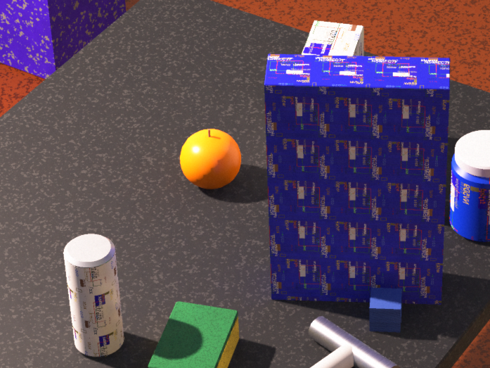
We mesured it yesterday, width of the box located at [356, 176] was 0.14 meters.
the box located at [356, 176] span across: 0.14 meters.
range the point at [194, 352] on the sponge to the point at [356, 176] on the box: 0.19 meters.
